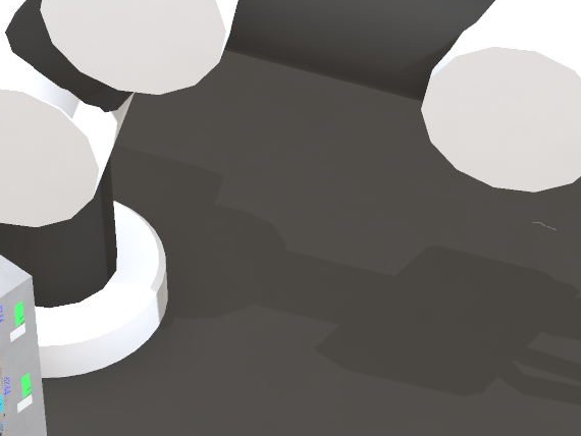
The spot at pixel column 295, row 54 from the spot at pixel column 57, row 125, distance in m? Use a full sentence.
Between the spot at pixel column 295, row 54 and the spot at pixel column 57, row 125, the distance is 0.15 metres.
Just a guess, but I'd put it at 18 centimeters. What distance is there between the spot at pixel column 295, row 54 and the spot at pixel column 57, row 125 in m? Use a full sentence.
The straight-line distance between the spot at pixel column 295, row 54 and the spot at pixel column 57, row 125 is 0.15 metres.
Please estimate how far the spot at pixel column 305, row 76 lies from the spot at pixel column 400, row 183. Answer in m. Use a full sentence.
The distance from the spot at pixel column 305, row 76 to the spot at pixel column 400, row 183 is 0.12 metres.
